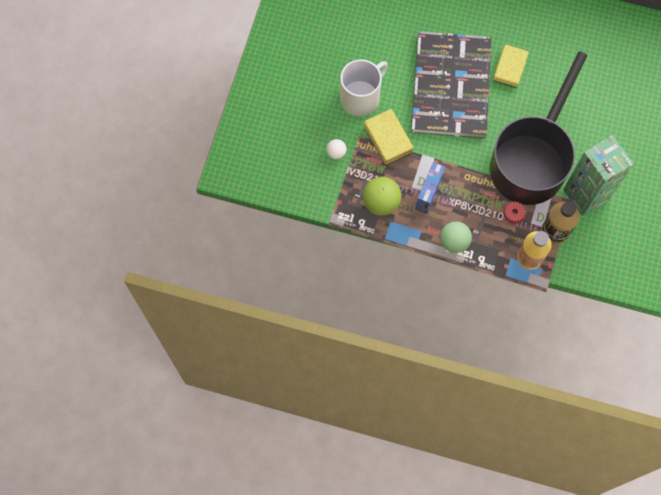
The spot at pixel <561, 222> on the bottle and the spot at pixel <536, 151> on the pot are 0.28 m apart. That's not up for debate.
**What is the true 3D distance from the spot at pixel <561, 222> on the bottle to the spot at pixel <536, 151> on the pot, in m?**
0.28 m

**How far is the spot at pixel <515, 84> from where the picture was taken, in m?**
about 3.06 m

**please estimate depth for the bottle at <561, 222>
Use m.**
about 2.82 m

